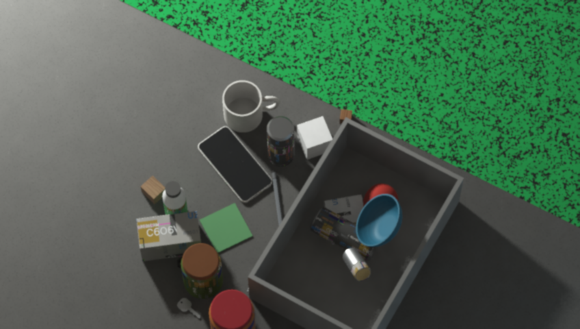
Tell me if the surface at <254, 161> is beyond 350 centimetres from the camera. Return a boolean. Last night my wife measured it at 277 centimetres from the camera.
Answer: false
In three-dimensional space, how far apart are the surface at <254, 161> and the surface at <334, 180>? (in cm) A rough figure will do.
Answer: 12
